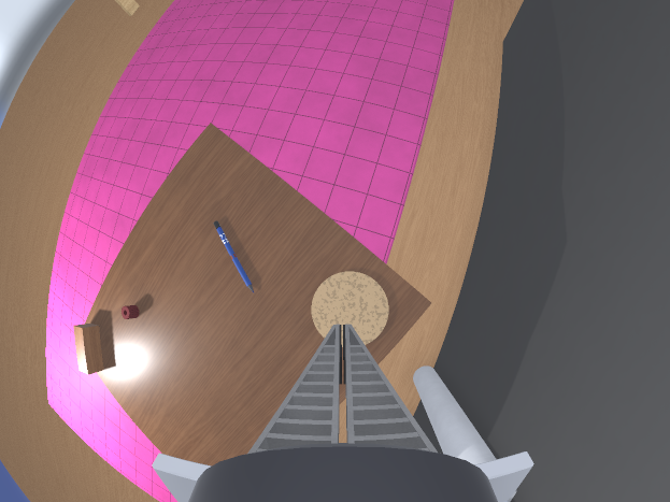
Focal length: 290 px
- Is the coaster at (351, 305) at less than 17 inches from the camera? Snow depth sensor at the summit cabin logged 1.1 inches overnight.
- Yes
